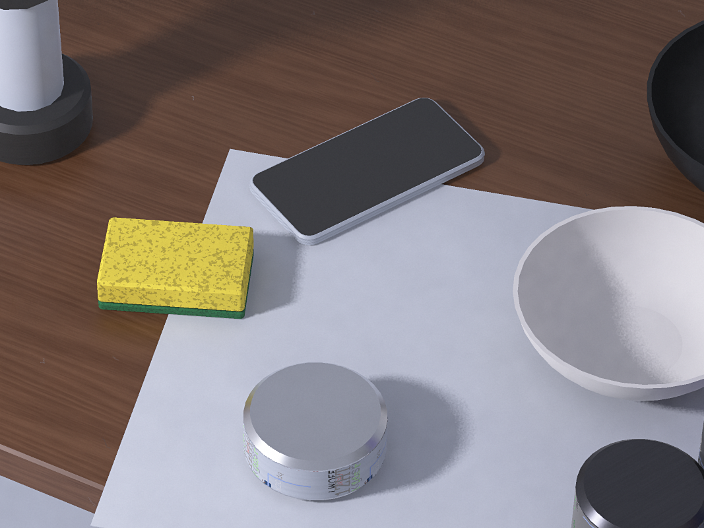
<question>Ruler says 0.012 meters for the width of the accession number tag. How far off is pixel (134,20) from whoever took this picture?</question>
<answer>2 meters</answer>
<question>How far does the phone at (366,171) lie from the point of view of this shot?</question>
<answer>1.9 meters</answer>
